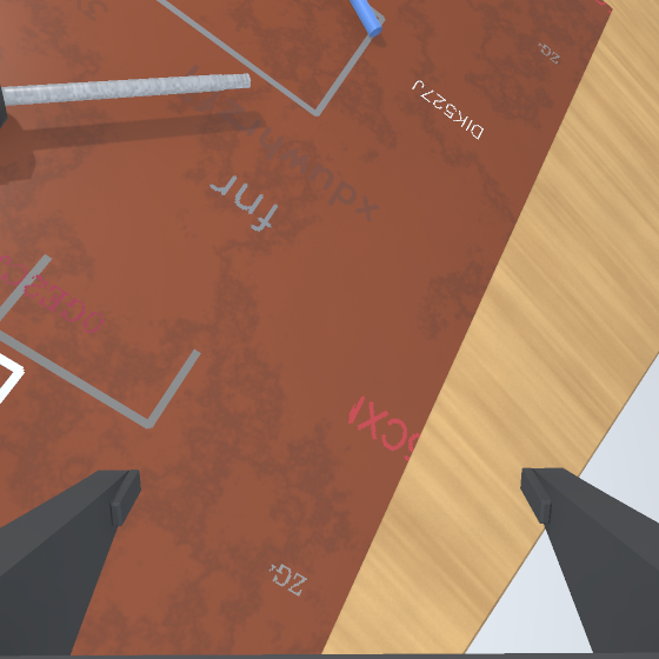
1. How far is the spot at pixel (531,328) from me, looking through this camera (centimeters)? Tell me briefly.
It's 26.3 centimeters away.
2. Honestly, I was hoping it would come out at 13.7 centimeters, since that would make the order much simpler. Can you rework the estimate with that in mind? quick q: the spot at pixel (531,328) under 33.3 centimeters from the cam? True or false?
true
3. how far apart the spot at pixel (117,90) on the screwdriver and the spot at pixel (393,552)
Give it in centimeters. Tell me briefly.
I'd say 17.7 centimeters.
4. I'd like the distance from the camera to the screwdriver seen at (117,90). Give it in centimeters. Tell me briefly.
Estimated at 21.1 centimeters.
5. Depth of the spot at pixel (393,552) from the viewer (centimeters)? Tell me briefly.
Roughly 21.7 centimeters.
